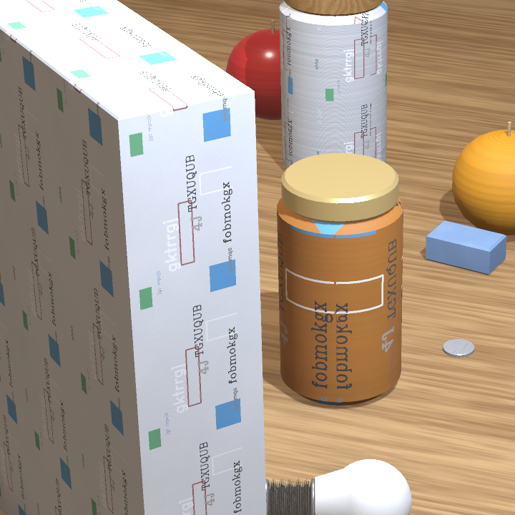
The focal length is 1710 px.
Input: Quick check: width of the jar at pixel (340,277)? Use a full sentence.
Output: The true width of the jar at pixel (340,277) is 7.1 centimeters.
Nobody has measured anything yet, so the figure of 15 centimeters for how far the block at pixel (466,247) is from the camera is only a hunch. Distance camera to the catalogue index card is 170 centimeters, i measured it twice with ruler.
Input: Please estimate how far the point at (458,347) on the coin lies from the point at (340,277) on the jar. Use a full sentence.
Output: The segment joining the point at (458,347) on the coin and the point at (340,277) on the jar has a length of 13.2 centimeters.
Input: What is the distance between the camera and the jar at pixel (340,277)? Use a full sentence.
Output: In camera coordinates, the jar at pixel (340,277) has a depth of 96.2 centimeters.
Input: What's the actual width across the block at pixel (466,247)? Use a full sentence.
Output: In reality, the block at pixel (466,247) is 2.9 centimeters wide.
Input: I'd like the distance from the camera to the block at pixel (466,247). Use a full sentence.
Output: In camera coordinates, the block at pixel (466,247) has a depth of 115.7 centimeters.
